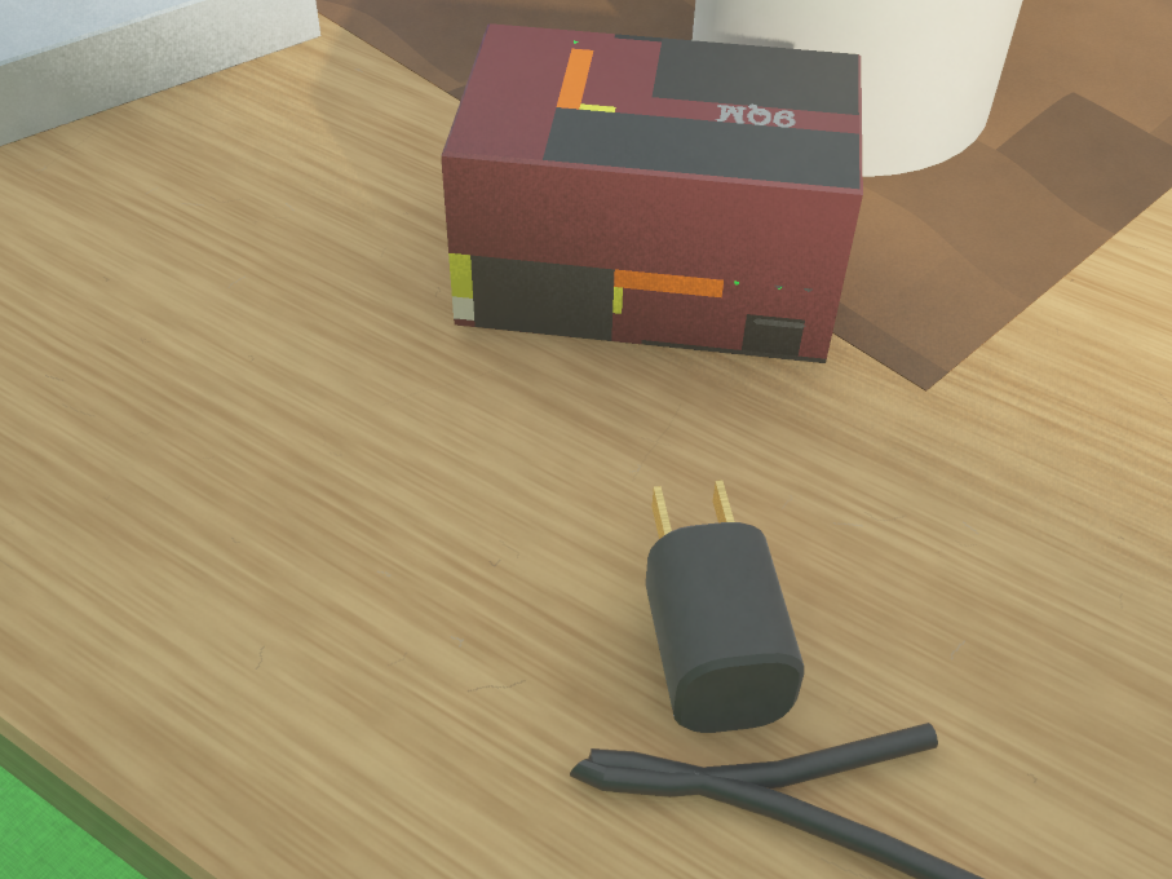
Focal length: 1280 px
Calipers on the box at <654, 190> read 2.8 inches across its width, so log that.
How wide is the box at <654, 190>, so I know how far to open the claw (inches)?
You said it's 2.8 inches.
